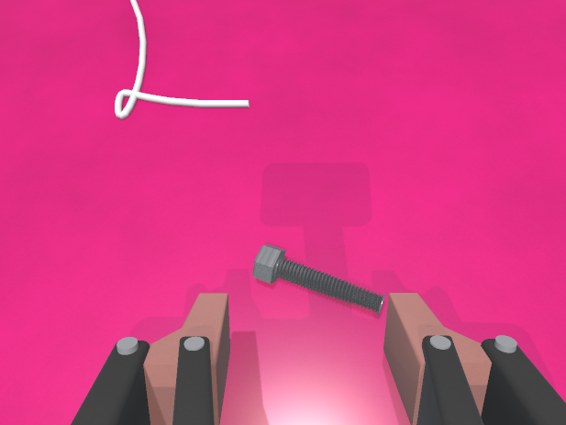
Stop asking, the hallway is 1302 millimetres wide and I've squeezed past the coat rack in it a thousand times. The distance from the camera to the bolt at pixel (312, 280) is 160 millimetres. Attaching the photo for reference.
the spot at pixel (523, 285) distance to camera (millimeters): 165
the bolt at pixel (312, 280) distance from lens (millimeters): 160
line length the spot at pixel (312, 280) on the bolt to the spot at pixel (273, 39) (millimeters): 140
